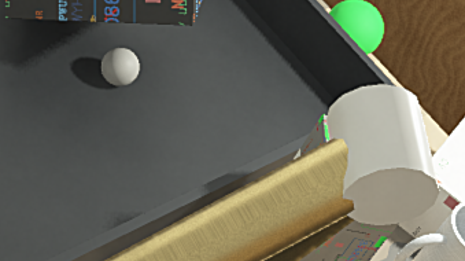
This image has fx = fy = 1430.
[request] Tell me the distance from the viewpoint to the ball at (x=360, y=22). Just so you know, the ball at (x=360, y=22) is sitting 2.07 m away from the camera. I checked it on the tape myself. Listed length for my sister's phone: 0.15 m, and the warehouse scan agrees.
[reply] That's 2.07 m.
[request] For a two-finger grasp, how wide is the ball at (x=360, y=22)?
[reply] 0.08 m wide.
